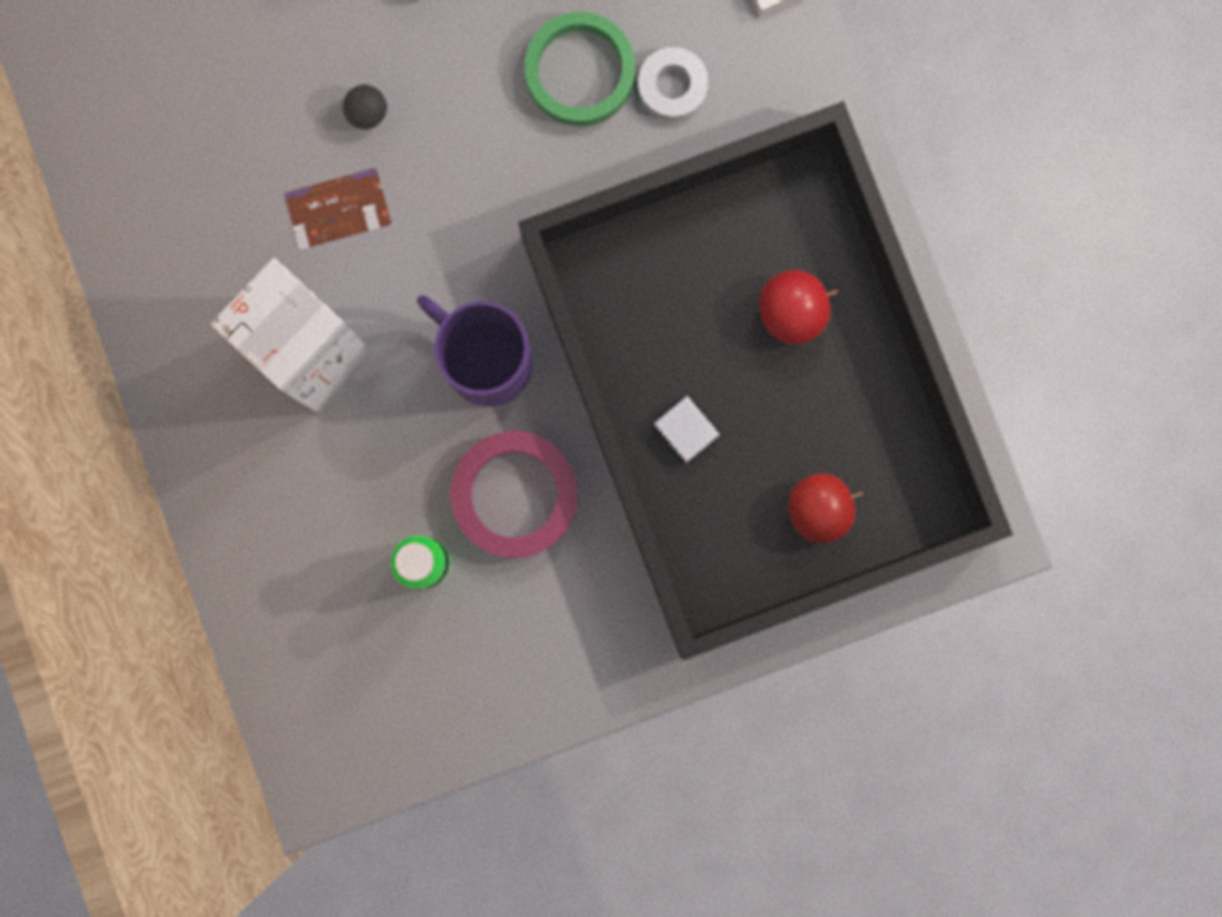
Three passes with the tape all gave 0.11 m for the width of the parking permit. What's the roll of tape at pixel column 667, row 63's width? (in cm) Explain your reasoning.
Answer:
Distance from the camera ≈ 170.2 cm
Opposite edges: (638, 84), (707, 84)
Span in pixels = 707 - 638 = 69 px
Focal length ≈ 1910 px
Actual span = distance from the camera * span in pixels / focal length = 170.2 * 69 / 1910 = 6.1 cm
